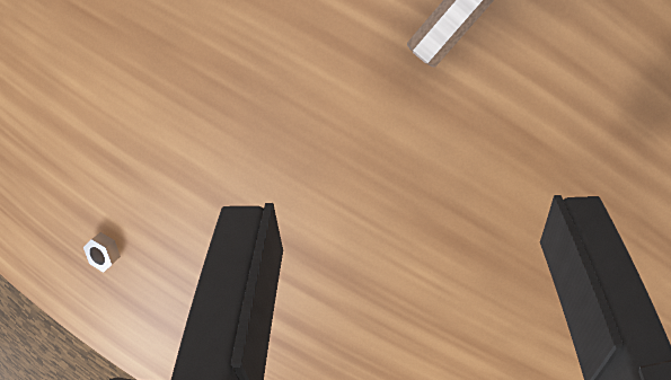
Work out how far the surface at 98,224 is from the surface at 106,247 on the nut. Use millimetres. 11
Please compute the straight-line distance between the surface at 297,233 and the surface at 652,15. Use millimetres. 128
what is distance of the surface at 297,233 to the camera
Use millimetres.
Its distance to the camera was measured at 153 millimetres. 153
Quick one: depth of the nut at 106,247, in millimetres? 168
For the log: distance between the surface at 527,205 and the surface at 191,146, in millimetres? 108
